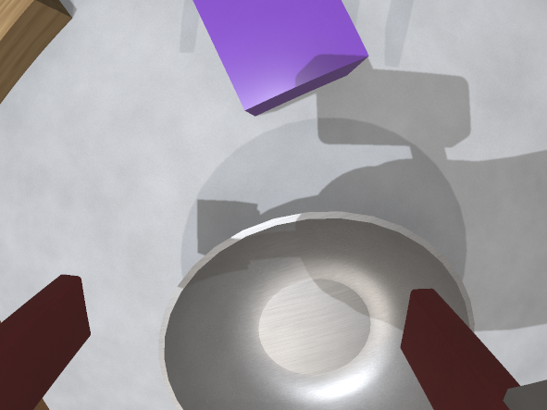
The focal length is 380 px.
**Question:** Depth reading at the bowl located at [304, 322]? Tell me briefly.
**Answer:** 215 mm from the camera.

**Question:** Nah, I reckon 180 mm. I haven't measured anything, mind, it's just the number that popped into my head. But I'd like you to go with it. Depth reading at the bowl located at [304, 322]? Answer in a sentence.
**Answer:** It's roughly 215 mm from the lens.

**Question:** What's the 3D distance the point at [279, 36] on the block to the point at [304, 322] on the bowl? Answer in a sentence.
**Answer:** They're about 157 mm apart.

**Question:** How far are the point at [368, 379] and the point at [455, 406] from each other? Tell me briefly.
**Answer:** Around 170 mm, point to point.

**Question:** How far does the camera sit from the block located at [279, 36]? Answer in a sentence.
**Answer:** I'd estimate 138 mm.

